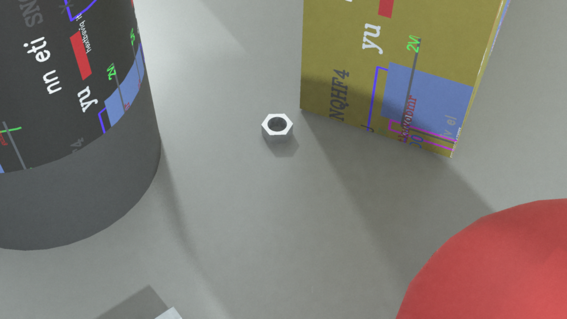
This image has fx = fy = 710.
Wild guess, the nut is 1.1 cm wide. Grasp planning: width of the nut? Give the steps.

Distance ≈ 24.7 cm
Edge pixels: (261, 128), (292, 128)
Span in pixels = 292 − 261 = 31 px
Actual span = distance × span in pixels ÷ focal length = 24.7 × 31 ÷ 710 = 1.1 cm
